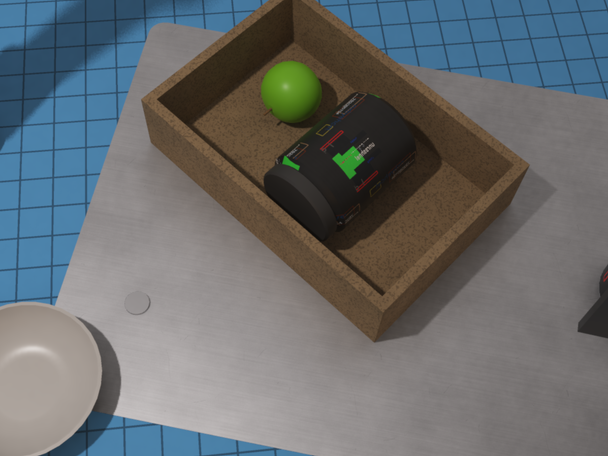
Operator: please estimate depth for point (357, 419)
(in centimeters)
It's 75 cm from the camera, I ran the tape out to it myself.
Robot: 75 cm
